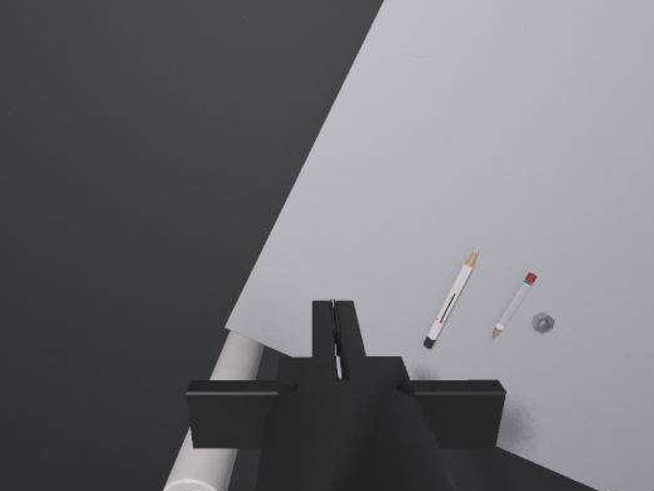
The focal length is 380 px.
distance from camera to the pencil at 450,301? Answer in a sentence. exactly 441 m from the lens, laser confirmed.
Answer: It looks closer to 441 millimeters, so I'd double-check that 441 m.
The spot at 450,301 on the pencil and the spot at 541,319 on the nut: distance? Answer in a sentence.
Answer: They're about 108 millimeters apart.
